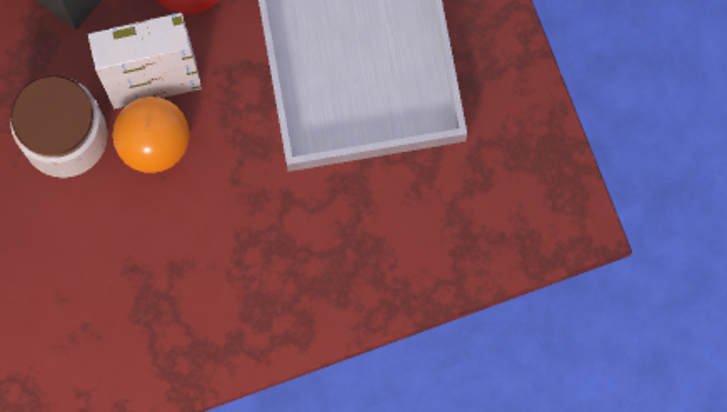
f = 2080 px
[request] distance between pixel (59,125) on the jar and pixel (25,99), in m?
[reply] 0.04 m
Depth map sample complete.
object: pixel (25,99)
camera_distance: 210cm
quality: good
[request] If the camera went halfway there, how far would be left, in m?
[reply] 1.05 m
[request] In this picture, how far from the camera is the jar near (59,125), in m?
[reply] 2.09 m
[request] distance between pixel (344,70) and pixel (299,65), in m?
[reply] 0.05 m
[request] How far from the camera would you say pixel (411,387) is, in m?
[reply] 2.84 m
